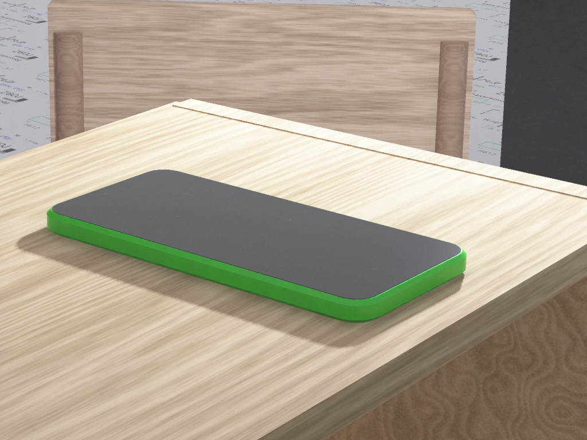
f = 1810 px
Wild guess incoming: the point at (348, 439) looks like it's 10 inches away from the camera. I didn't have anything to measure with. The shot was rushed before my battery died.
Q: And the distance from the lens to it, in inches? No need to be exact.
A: 32
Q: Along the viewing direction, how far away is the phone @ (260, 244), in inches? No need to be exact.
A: 25
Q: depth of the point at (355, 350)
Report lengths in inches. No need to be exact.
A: 22
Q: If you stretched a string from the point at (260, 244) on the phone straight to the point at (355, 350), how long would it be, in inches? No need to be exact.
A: 3
